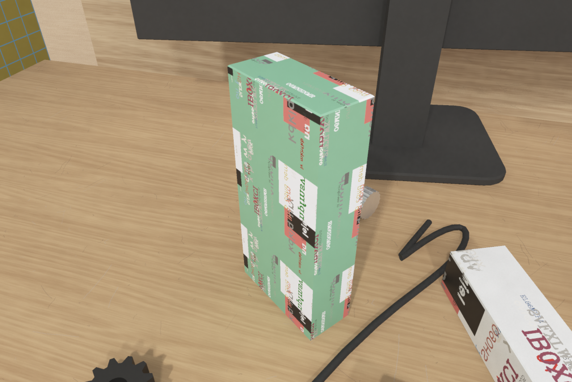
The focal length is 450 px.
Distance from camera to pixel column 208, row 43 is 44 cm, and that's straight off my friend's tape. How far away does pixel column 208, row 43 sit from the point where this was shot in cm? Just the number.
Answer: 44
